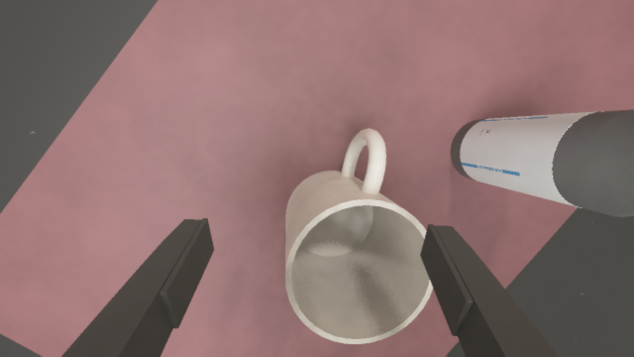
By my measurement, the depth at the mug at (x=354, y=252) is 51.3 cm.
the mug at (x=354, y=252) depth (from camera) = 51.3 cm
